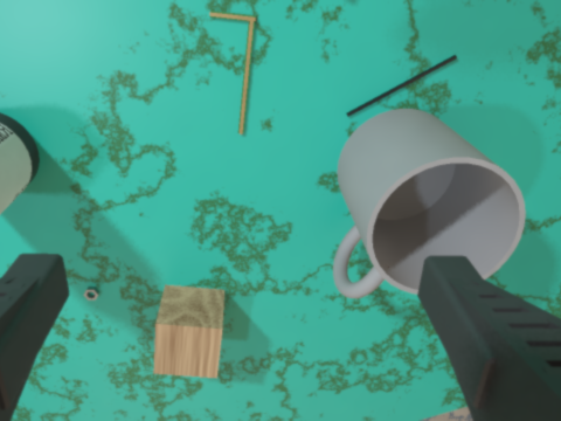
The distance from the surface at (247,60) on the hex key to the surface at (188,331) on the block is 7.5 inches.
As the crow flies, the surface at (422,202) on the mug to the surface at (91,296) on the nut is 10.4 inches.
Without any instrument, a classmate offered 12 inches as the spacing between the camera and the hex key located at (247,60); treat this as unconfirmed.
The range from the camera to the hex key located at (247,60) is 12.2 inches.
